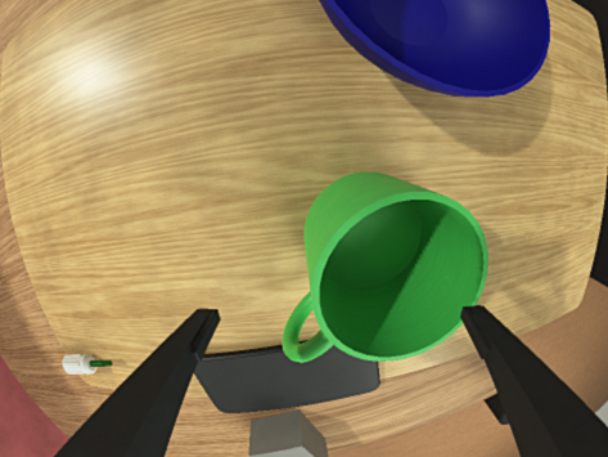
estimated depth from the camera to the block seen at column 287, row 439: 20 cm
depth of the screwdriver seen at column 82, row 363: 19 cm
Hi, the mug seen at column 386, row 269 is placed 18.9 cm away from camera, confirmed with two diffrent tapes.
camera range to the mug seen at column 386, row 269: 18.9 cm
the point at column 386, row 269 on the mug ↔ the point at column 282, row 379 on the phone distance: 12.6 cm
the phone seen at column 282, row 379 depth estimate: 21.1 cm
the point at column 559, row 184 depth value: 17.8 cm
